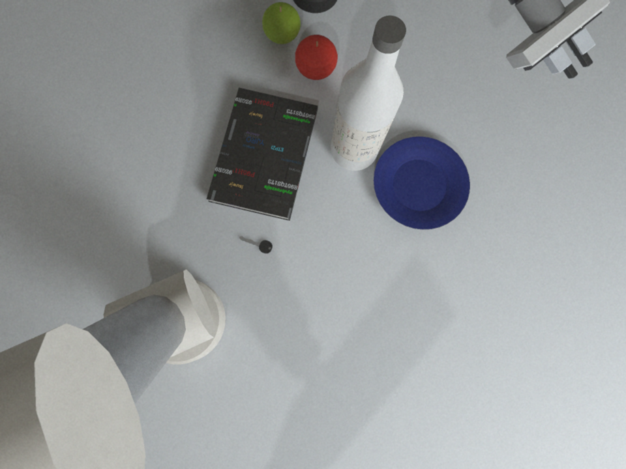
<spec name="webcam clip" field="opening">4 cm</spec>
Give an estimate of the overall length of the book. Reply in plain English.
The true length of the book, not its pixel size, is 19 cm.
